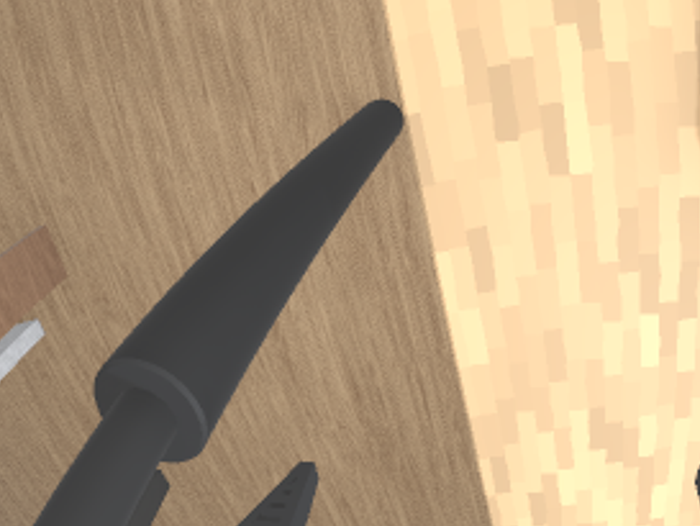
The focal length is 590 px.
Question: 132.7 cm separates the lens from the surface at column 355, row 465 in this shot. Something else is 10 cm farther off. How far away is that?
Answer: That comes to 142.7 cm.

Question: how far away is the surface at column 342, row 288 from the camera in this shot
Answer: That's 112.7 cm.

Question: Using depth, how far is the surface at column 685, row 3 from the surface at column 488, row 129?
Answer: I get 9.4 cm.

